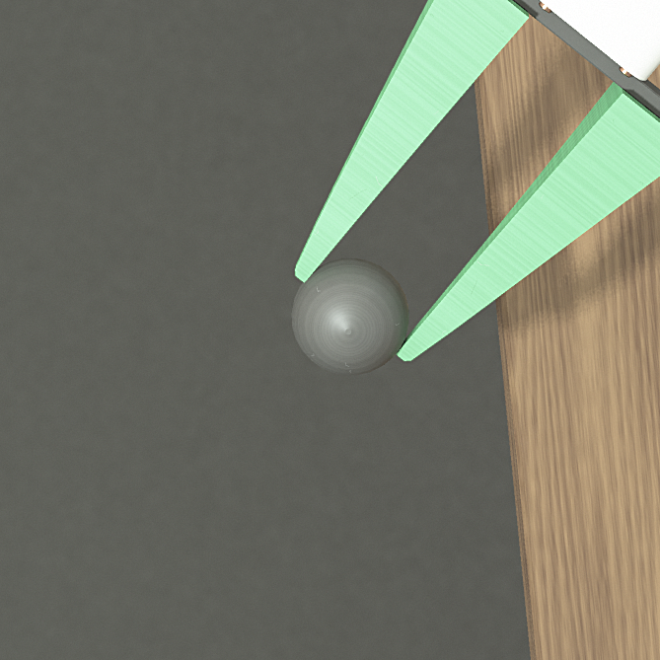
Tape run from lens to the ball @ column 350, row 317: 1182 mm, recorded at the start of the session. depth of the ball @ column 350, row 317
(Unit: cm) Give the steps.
Distance = 118.2 cm, as given
There's nothing to calculate: the depth is 118.2 cm.
